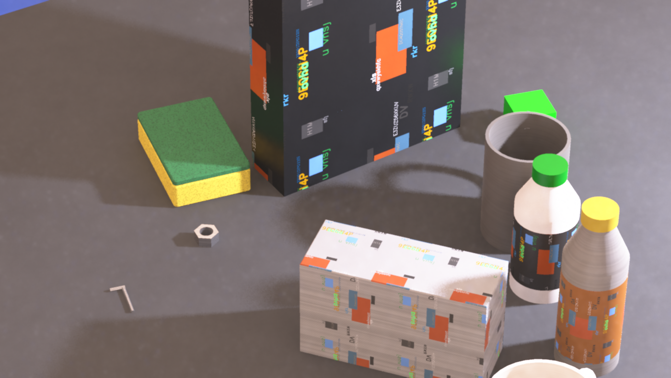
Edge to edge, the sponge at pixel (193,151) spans 0.08 metres.
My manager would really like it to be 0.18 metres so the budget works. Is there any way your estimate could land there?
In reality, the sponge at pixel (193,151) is 0.08 metres wide.
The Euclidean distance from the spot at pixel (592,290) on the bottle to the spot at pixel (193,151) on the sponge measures 0.44 metres.
